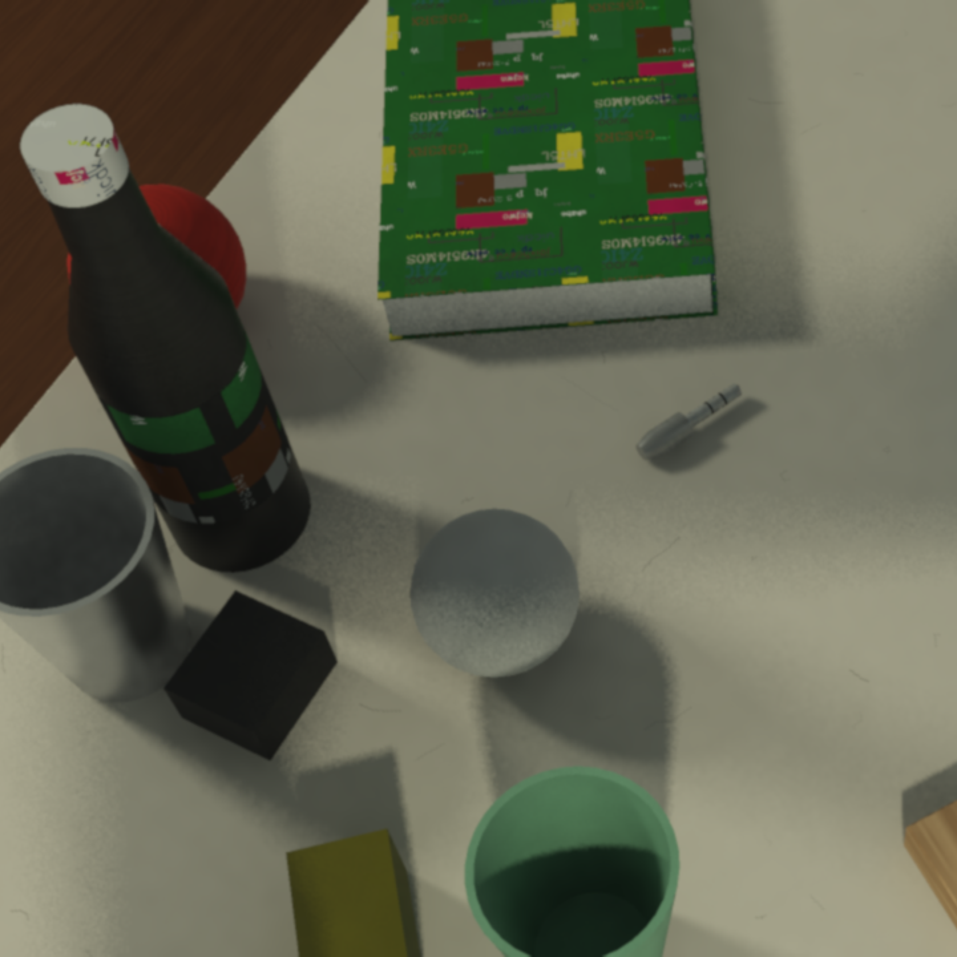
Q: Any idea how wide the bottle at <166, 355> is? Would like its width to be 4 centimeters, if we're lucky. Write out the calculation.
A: Depth ≈ 66.7 cm
Endpoints: (85, 374), (232, 300)
Apparent span = sqrt((232 - 85)^2 + (374 - 300)^2) = 165 px
Focal length ≈ 1830 px
Real span = depth * apparent span / focal length = 66.7 * 165 / 1830 = 6.0 cm
